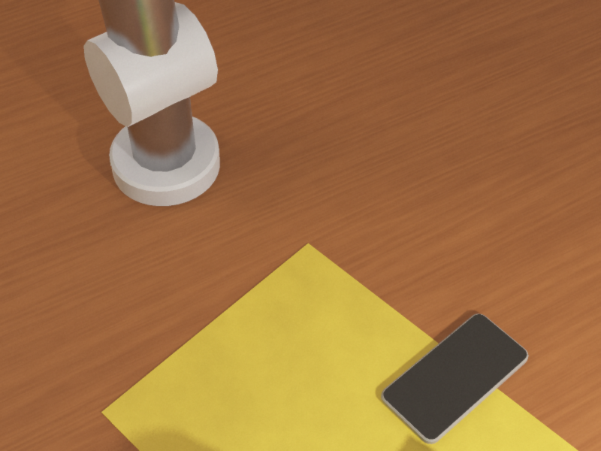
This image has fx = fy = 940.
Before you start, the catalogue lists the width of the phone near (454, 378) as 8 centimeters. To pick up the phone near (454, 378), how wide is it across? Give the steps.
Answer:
Real size = 8.0 cm, as given
There's nothing to calculate: the width is 8.0 cm.
